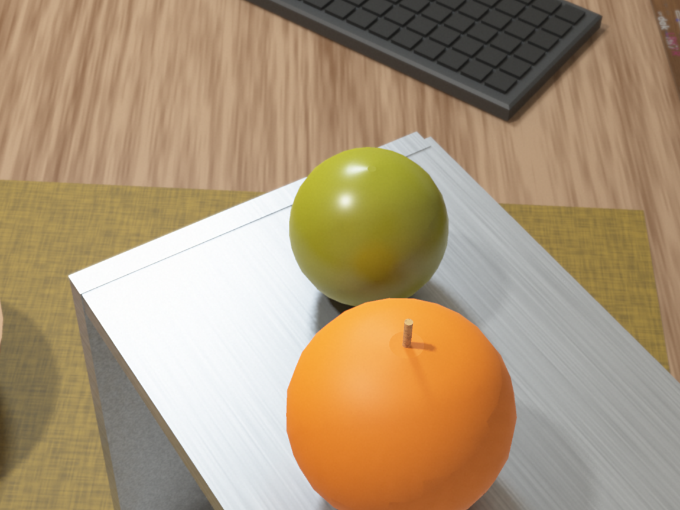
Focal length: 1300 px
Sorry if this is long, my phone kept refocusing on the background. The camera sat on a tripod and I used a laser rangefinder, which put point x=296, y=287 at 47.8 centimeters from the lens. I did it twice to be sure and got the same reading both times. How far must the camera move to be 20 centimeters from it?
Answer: 27.8 centimeters
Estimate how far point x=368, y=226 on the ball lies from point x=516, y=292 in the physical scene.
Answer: 7.6 centimeters
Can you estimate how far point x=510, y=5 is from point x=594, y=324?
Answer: 50.2 centimeters
